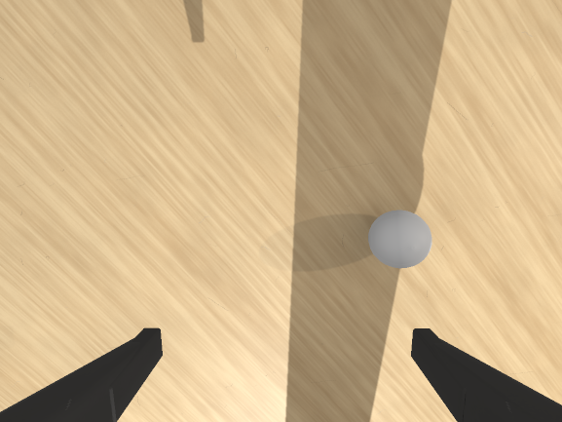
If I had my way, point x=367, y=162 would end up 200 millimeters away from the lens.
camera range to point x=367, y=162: 187 millimeters
